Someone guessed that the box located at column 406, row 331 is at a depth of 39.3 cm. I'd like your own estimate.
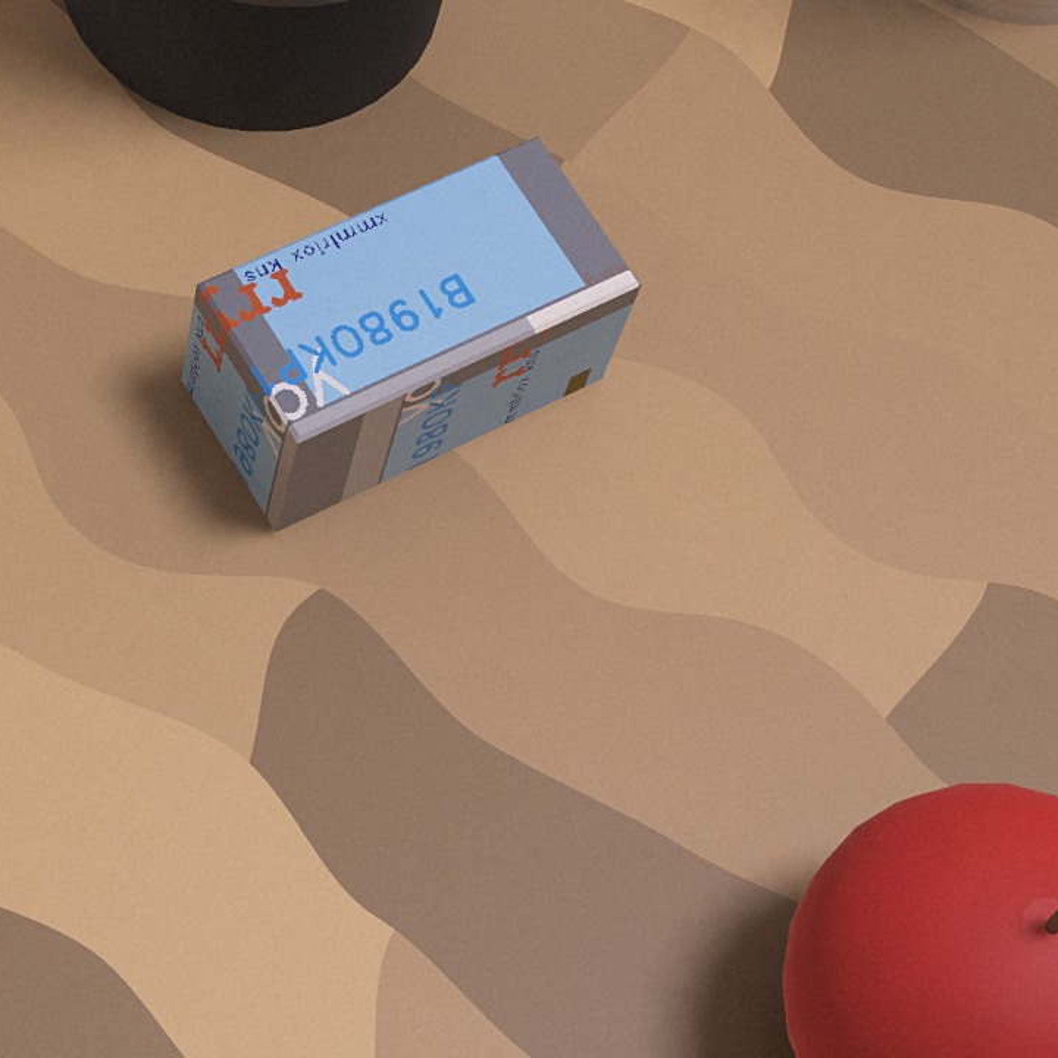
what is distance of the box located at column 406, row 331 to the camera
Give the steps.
Physical size ≈ 4.7 cm
Edges: (356, 216), (463, 443)
Size in the image = √((463 − 356)² + (443 − 216)²) = 251 px
Focal length ≈ 2990 px
Depth = focal length × physical size / size in the image = 2990 × 4.7 / 251 = 56.0 cm
